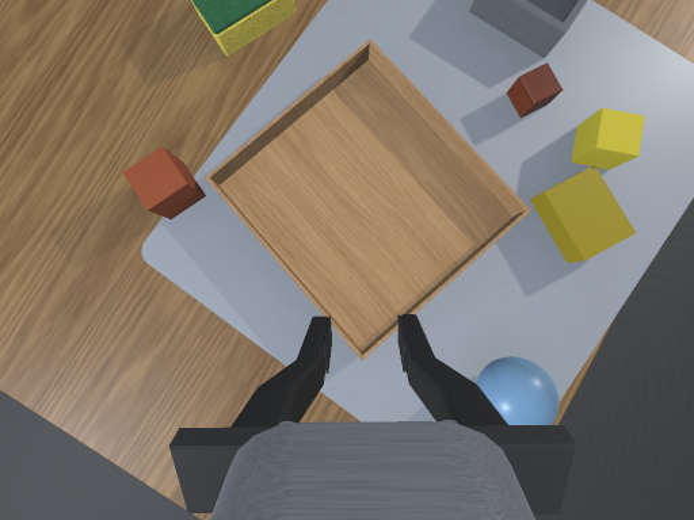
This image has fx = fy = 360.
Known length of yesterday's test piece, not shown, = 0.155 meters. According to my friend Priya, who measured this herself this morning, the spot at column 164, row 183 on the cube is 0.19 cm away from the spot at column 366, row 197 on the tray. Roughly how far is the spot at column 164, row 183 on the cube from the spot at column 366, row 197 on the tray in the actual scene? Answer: That 0.19 cm doesn't fit this picture. I'd estimate 0.191 meters.
